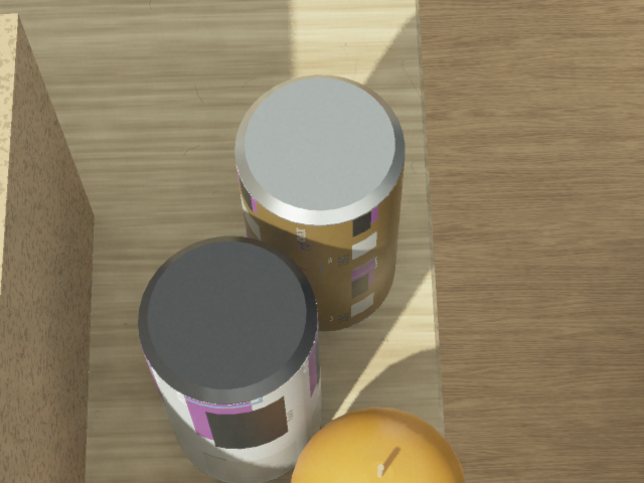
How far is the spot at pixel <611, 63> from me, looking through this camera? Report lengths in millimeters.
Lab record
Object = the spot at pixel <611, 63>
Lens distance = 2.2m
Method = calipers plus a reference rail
2200 millimeters.
